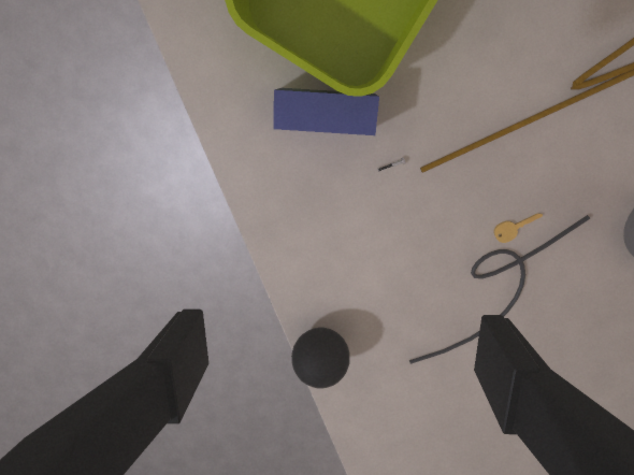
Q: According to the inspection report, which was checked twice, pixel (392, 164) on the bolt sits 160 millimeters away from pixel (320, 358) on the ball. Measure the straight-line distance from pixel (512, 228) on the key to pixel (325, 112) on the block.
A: ~174 millimeters
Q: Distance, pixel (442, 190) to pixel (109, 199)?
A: ~962 millimeters
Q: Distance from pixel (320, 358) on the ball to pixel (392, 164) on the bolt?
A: 160 millimeters
